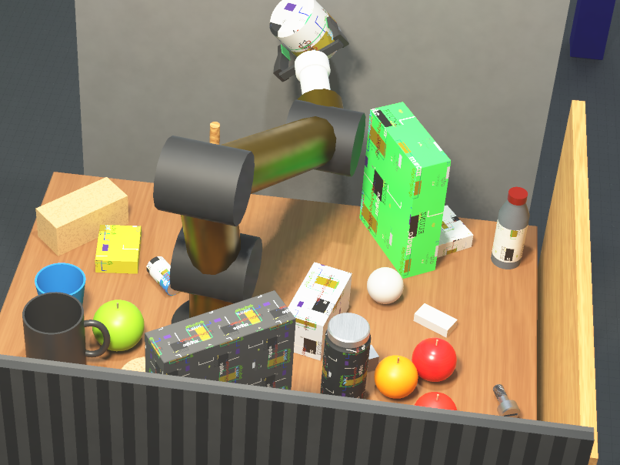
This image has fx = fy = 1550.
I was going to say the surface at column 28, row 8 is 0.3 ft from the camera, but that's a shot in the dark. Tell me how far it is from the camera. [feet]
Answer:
14.8 ft
